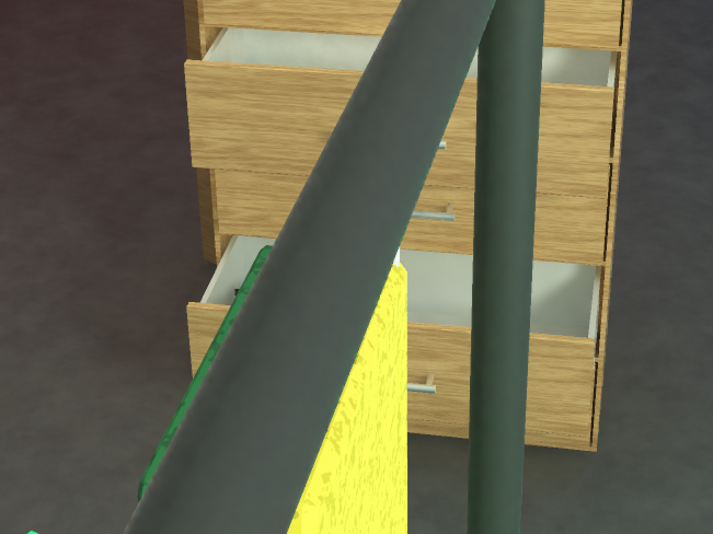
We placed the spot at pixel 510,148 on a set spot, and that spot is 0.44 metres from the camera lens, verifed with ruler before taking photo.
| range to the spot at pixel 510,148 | 0.44 metres |
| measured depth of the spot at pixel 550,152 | 1.96 metres |
